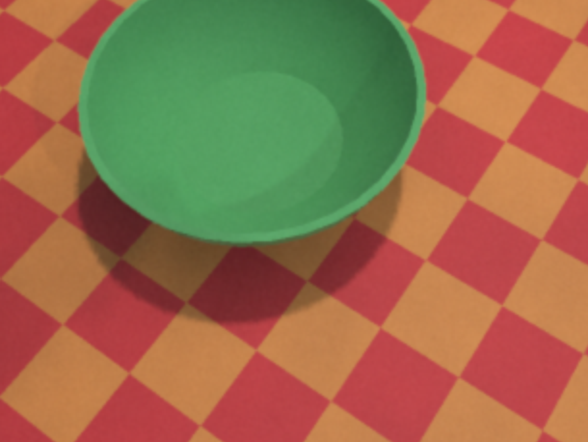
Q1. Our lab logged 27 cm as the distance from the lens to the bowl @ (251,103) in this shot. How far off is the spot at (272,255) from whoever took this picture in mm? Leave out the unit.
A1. 250

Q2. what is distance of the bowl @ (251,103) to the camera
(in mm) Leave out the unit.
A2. 270

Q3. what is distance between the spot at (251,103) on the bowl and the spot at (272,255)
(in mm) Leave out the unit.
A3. 50

